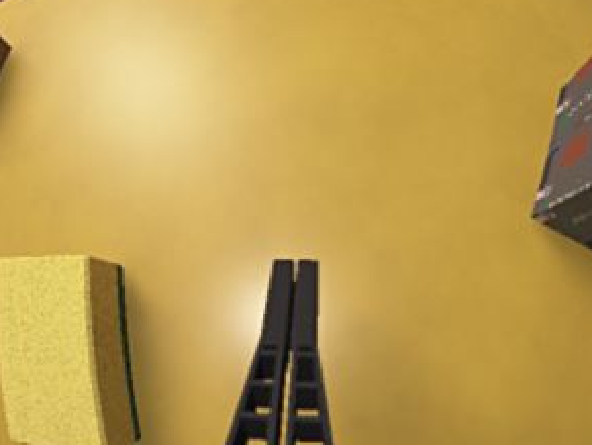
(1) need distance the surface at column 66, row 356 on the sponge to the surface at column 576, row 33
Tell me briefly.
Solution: Estimated: 0.372 meters.
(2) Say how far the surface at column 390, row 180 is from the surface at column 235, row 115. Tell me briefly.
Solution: About 0.092 meters apart.
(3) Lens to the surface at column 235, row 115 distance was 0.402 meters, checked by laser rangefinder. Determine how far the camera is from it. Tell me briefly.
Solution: According to the information above, 0.402 meters.
